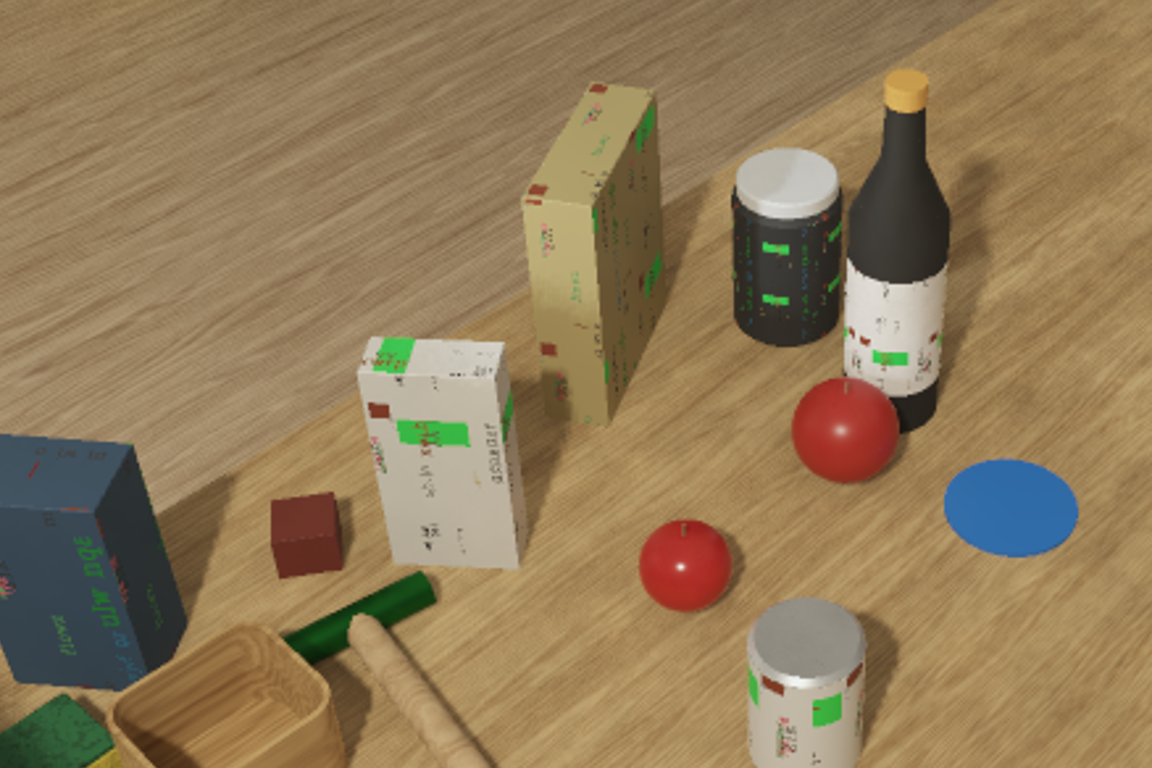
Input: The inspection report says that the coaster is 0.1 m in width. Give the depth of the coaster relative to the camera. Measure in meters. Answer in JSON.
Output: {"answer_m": 1.38}
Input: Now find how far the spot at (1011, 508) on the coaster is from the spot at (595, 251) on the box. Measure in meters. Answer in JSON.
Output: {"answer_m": 0.37}
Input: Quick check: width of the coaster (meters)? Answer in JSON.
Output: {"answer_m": 0.1}
